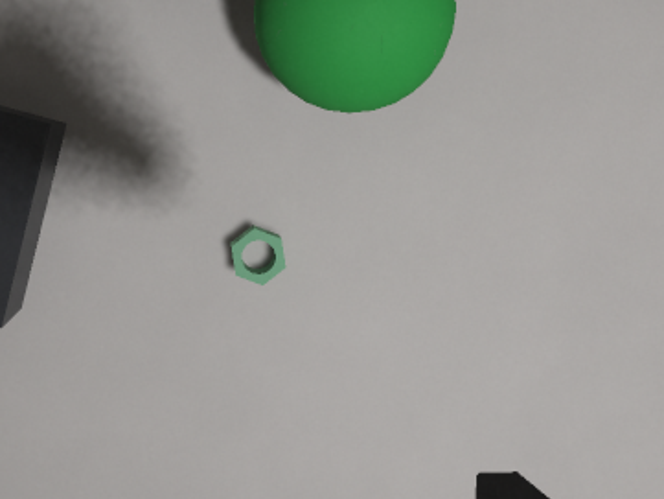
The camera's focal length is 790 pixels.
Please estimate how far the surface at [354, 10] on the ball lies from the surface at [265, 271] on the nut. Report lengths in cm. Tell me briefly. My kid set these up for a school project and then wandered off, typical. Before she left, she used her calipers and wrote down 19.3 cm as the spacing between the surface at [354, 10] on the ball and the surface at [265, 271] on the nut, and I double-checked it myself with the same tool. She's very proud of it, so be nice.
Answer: I get 19.3 cm.
